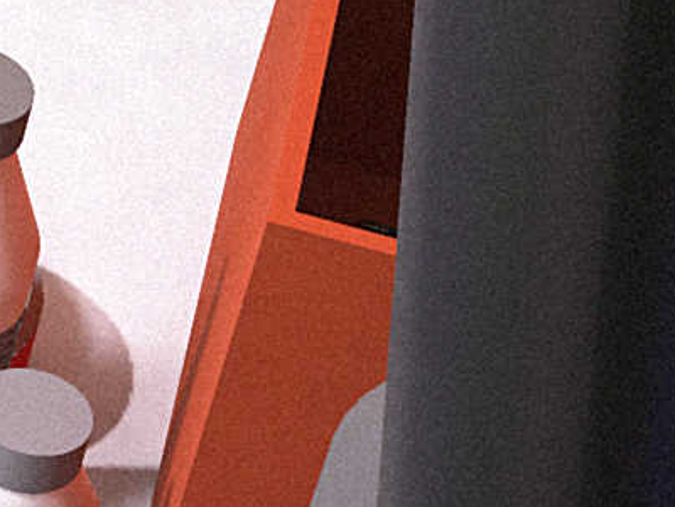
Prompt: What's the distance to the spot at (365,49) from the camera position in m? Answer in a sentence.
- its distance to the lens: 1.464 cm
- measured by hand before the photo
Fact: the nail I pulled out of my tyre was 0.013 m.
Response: It looks closer to 1.464 m, so I'd double-check that 1.464 cm.

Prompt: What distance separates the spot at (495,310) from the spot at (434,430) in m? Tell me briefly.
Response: Around 0.027 m.

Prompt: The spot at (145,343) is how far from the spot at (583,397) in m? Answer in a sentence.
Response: They're about 0.736 m apart.

